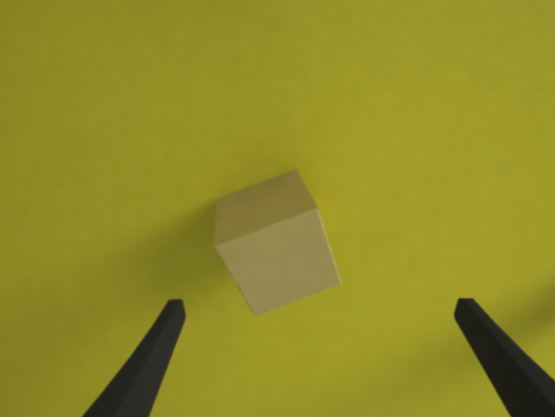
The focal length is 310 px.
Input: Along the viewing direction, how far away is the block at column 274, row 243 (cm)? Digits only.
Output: 13.3
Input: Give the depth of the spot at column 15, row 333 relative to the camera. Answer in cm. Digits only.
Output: 19.3
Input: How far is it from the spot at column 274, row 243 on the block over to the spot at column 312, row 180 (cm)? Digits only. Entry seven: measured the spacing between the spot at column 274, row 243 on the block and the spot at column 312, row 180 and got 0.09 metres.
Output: 9
